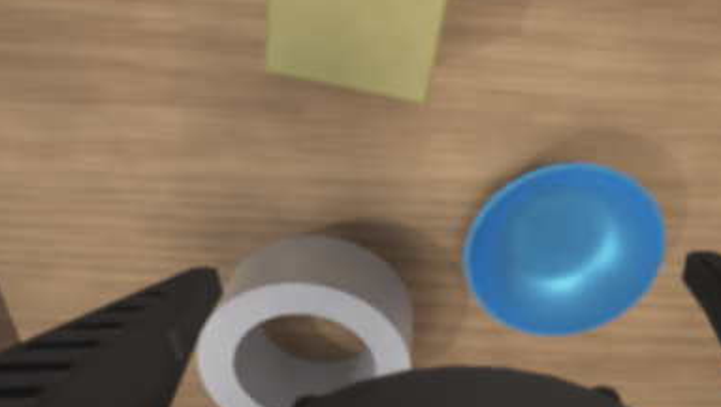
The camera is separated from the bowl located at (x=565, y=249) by 0.303 meters.
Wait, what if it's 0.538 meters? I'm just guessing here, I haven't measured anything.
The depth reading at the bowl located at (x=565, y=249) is 0.303 meters.
